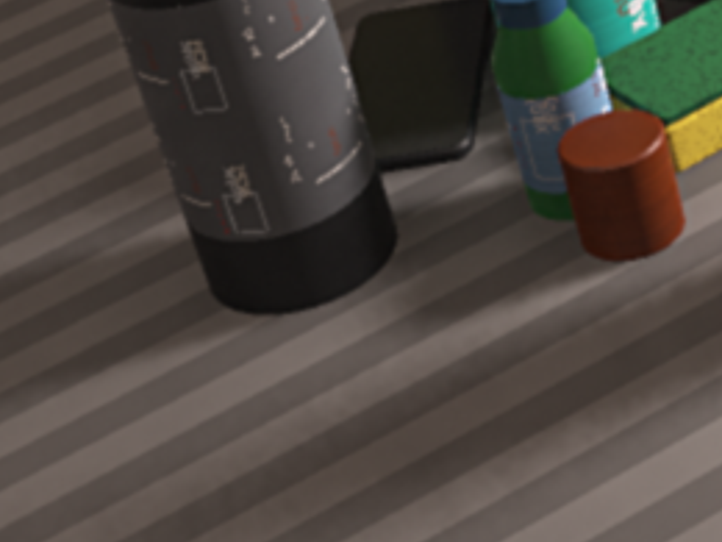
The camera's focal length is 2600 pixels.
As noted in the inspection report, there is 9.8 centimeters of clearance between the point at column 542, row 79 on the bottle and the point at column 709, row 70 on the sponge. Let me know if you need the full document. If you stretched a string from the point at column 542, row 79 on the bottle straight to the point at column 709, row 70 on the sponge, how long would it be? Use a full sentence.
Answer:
Measured in 3D, the distance from the point at column 542, row 79 on the bottle to the point at column 709, row 70 on the sponge is 9.8 centimeters.
